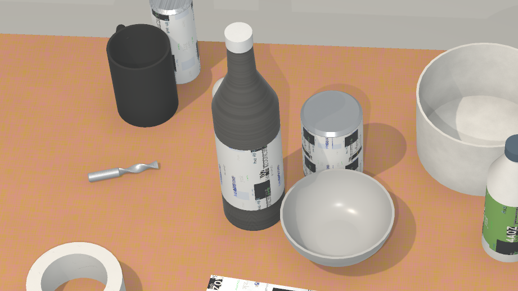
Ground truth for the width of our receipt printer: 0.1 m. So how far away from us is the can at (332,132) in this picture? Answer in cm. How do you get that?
Actual size ≈ 7.2 cm
Endpoints: (301, 134), (362, 130)
Size in pixels = √((362 − 301)² + (134 − 130)²) = 61 px
Focal length ≈ 1600 px
Depth = focal length × actual size ÷ size in pixels = 1600 × 7.2 ÷ 61 = 188.9 cm
